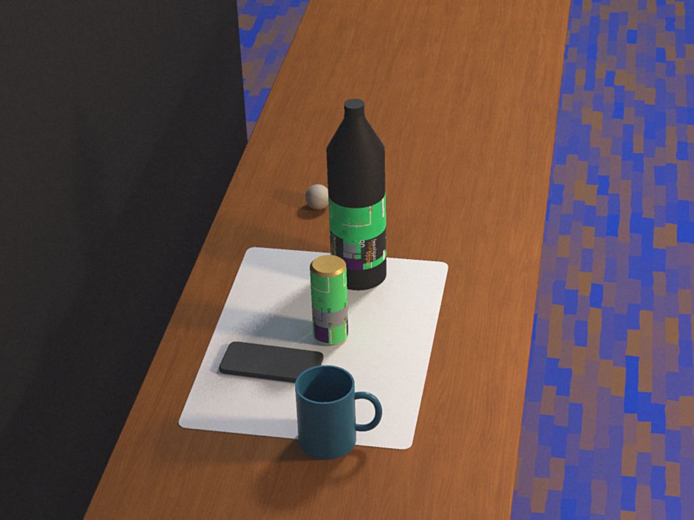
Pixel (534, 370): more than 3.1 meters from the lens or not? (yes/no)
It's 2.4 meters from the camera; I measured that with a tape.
no
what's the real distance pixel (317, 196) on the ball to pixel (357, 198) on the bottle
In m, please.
I get 0.19 meters.
